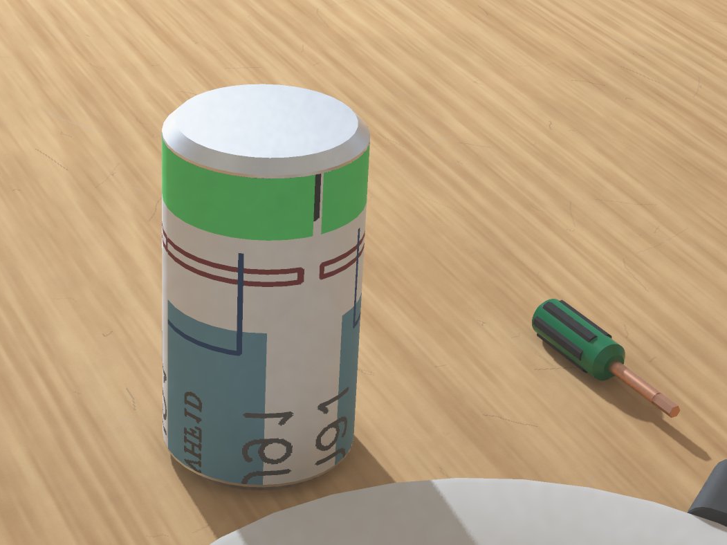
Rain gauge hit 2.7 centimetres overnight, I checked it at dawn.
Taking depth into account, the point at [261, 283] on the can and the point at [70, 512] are 10.2 centimetres apart.
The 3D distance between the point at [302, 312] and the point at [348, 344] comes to 2.9 centimetres.
